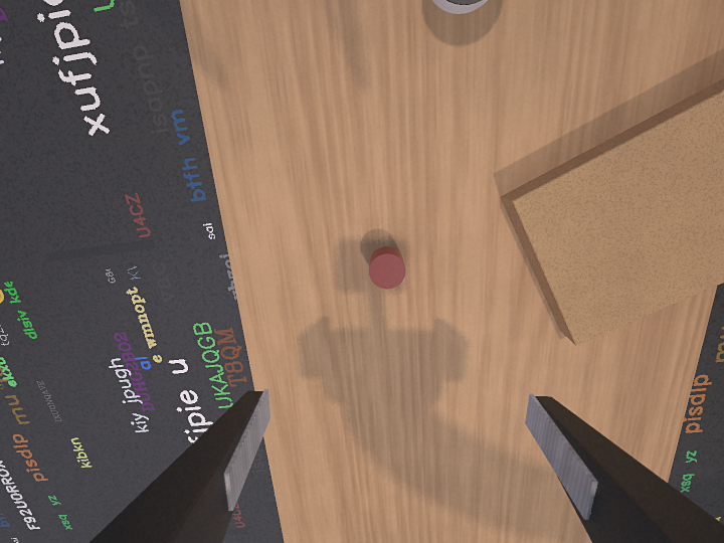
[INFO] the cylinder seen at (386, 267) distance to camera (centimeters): 27
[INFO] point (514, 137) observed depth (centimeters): 26
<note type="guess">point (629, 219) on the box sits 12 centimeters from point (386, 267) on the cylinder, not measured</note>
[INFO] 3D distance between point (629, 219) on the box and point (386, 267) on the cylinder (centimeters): 18
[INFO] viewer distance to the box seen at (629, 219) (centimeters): 25
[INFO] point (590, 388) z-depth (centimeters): 33
